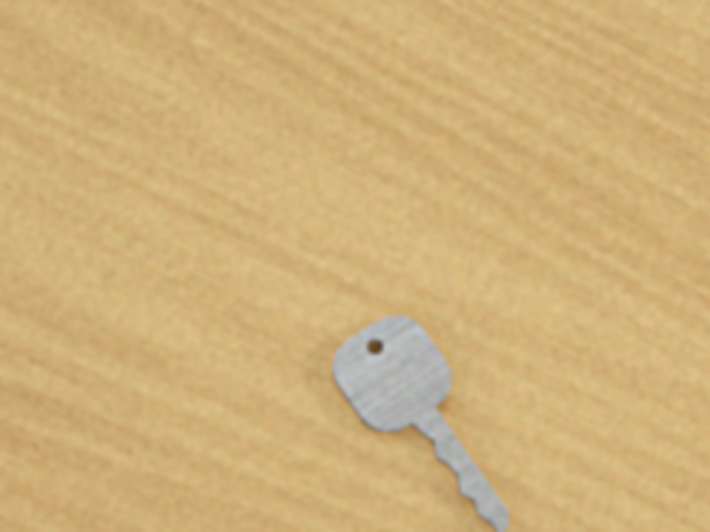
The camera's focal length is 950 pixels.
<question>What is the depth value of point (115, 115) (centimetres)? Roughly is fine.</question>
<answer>23</answer>
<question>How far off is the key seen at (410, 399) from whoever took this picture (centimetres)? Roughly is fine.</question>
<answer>21</answer>
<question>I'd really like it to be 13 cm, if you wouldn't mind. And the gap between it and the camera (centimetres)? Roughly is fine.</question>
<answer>21</answer>
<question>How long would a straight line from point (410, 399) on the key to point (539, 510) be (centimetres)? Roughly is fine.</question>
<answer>4</answer>
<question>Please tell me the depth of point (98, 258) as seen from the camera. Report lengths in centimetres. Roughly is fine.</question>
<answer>22</answer>
